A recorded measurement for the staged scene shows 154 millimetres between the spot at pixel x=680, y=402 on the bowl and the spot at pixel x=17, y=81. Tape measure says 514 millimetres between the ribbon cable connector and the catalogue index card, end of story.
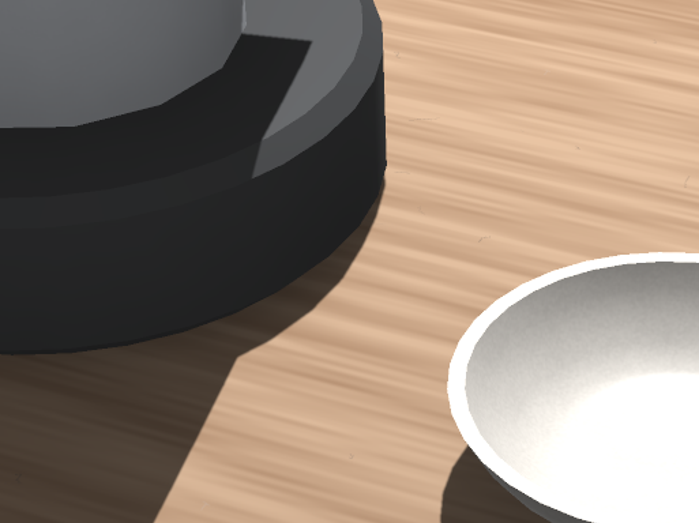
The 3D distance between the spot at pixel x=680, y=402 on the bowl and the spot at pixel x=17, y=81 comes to 154 millimetres.
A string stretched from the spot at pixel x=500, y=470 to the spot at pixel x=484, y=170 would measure 142 millimetres.
